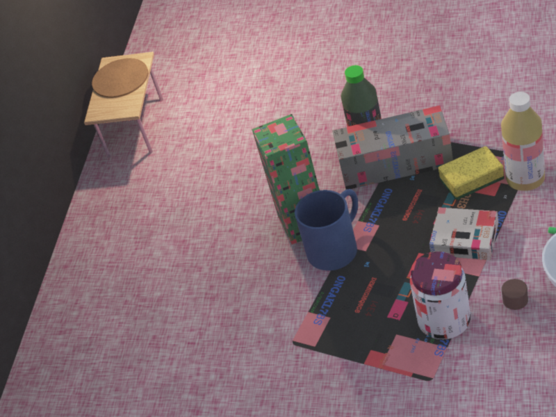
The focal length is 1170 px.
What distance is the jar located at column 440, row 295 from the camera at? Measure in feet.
about 5.2 feet
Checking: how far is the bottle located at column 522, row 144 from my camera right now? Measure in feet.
about 5.8 feet
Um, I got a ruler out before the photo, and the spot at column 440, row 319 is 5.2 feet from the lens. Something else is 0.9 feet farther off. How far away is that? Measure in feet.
6.1 feet
